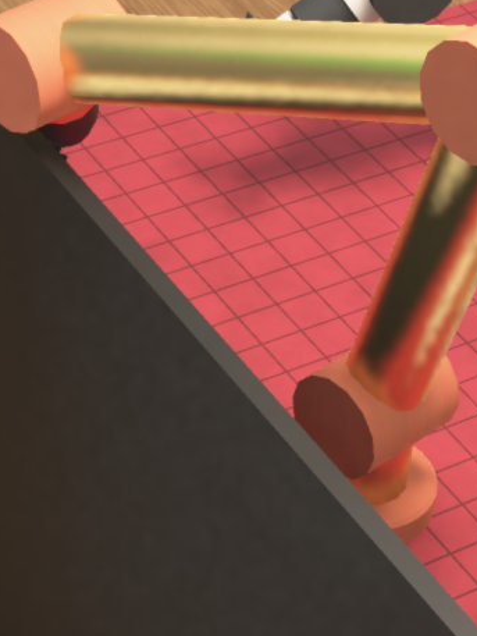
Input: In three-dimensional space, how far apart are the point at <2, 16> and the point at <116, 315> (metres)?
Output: 0.29 m
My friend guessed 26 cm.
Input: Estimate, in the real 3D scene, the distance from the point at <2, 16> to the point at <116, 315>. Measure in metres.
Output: 0.29 m
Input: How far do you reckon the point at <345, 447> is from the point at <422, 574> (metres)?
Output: 0.39 m
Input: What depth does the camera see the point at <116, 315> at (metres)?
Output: 2 m
